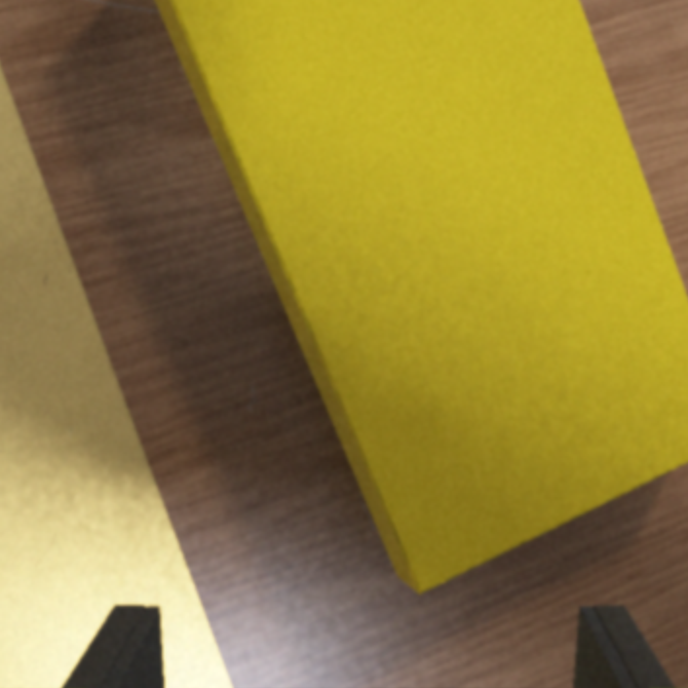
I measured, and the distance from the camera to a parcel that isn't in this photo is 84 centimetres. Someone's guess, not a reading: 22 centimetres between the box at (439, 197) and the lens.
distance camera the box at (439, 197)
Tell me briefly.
The box at (439, 197) sits about 21 centimetres away.
